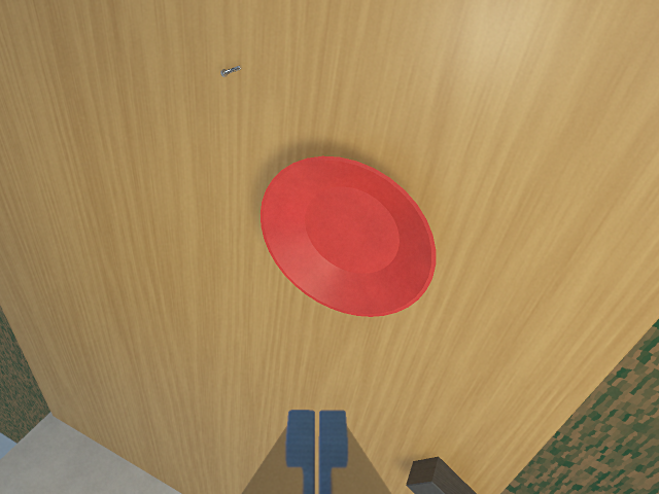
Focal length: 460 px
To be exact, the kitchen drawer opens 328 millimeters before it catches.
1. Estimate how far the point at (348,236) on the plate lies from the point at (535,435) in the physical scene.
Roughly 247 millimeters in a straight line.
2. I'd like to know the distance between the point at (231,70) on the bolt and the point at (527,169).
I get 212 millimeters.
